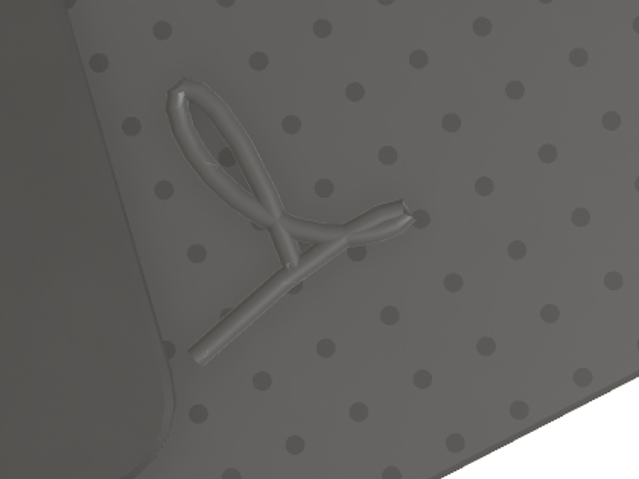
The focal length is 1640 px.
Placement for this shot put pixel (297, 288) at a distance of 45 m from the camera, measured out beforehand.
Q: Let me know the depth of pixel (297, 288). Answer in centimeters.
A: Roughly 45 cm. The 45 m figure must have the wrong number or unit.
